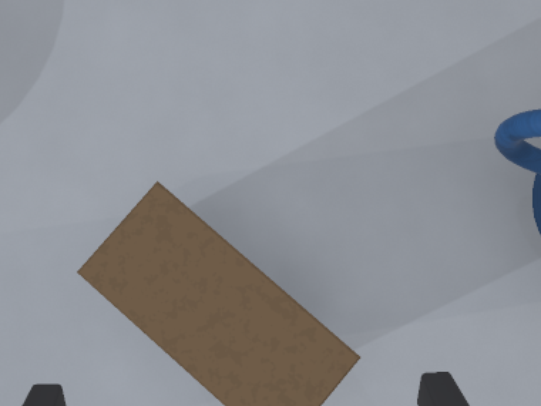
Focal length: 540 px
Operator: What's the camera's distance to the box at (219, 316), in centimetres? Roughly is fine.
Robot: 16 cm
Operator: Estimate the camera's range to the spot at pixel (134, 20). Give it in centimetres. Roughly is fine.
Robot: 26 cm
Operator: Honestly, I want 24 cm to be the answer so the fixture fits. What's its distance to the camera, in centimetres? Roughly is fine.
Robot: 26 cm
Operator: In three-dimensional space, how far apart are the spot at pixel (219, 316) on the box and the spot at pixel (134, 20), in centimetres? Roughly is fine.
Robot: 16 cm
